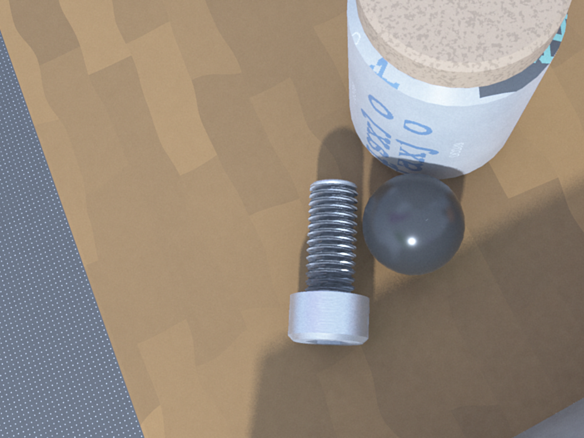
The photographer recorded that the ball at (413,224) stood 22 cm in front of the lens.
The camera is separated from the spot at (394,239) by 22.3 cm.
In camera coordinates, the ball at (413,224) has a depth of 22 cm.
